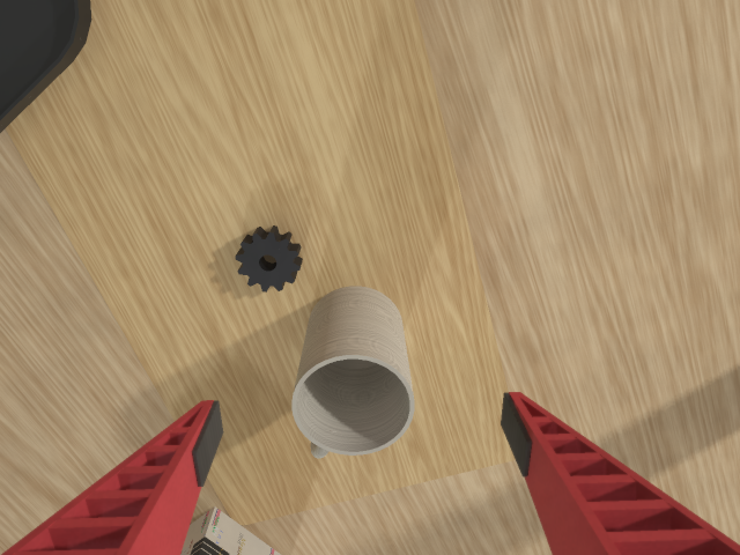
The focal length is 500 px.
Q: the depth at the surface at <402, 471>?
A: 0.483 m
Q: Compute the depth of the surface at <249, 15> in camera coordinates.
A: 0.327 m
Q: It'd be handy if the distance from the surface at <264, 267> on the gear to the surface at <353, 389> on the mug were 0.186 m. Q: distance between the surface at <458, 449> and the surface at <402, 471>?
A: 0.058 m
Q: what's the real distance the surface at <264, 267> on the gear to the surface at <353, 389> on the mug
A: 0.121 m
